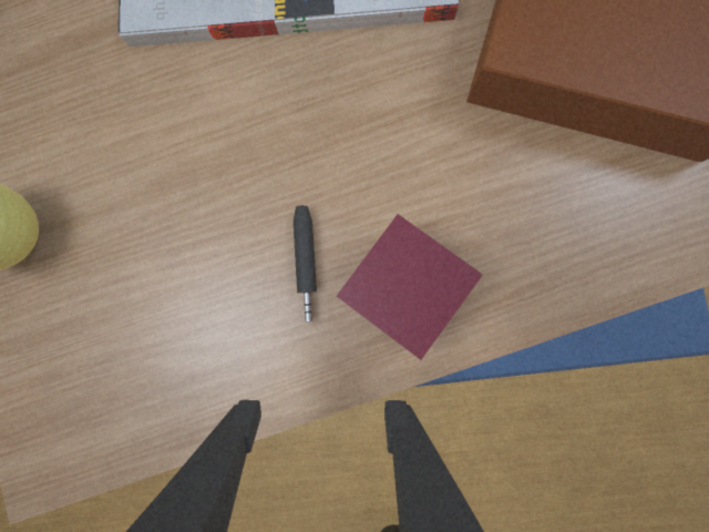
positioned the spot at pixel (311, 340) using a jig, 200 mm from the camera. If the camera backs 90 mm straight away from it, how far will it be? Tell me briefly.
That comes to 290 mm.
